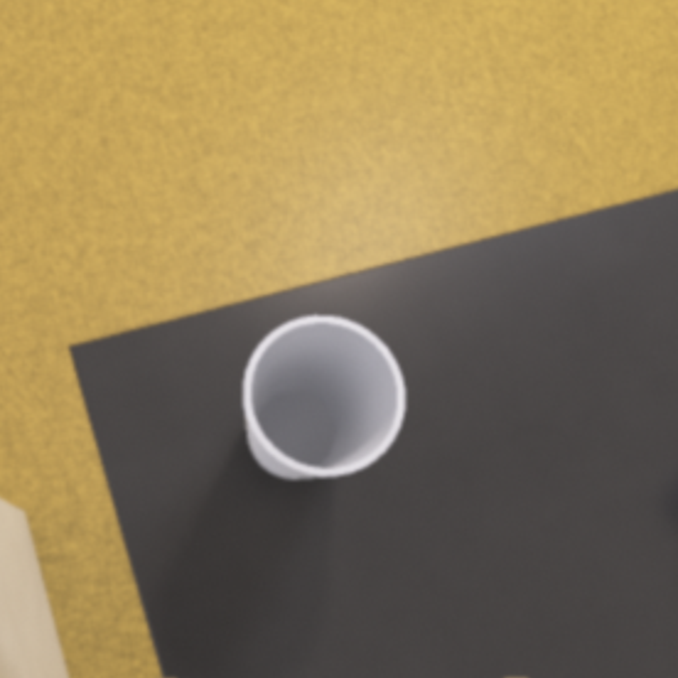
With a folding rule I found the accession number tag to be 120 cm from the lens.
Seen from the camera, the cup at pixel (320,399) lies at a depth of 48 cm.
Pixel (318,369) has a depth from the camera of 45 cm.
